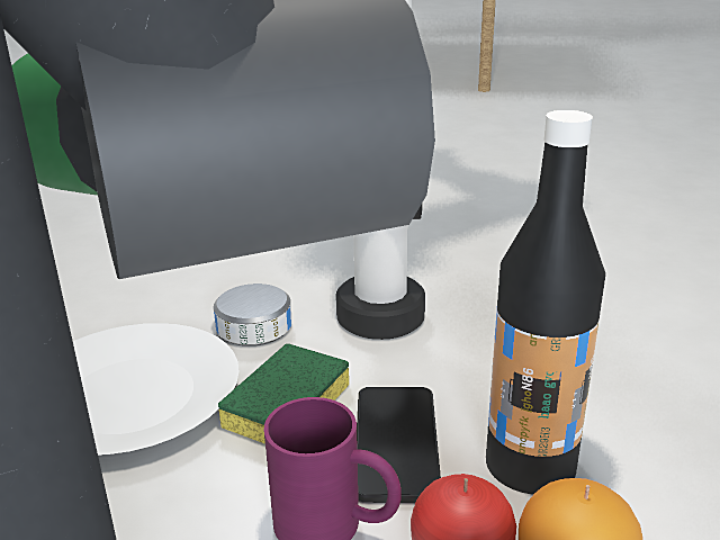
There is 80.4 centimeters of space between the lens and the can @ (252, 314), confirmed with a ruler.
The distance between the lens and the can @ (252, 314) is 80.4 centimeters.
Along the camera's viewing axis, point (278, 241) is 26.3 centimeters out.
